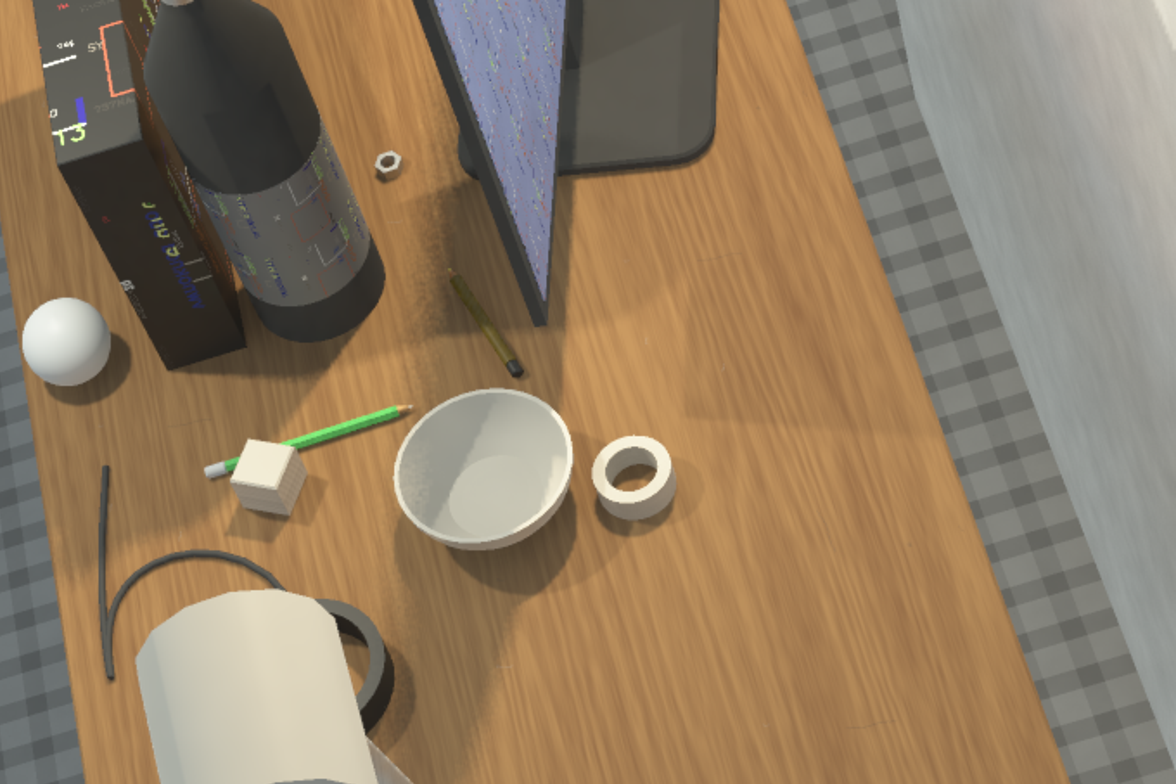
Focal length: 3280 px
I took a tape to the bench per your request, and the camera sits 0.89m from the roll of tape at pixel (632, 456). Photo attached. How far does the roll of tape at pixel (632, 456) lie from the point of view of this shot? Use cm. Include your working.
Depth: about 89.0 cm (from the question)
So the depth is 89.0 cm.
